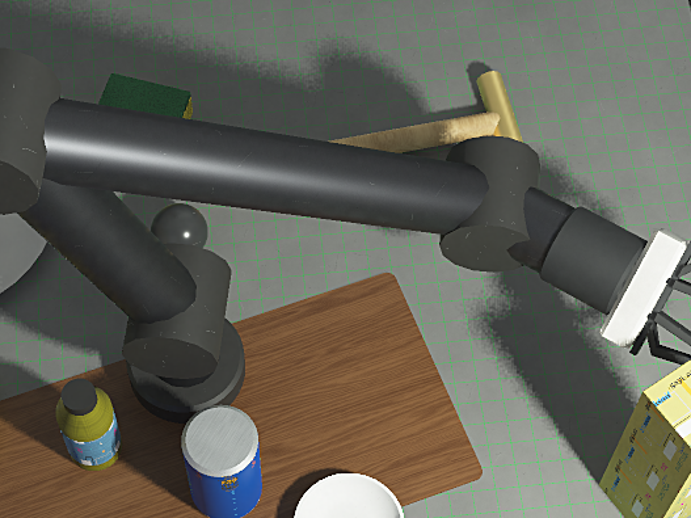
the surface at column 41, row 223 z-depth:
1180 millimeters
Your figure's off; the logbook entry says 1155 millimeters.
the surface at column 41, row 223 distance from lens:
1155 millimeters
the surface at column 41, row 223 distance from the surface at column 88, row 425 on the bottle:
236 millimeters
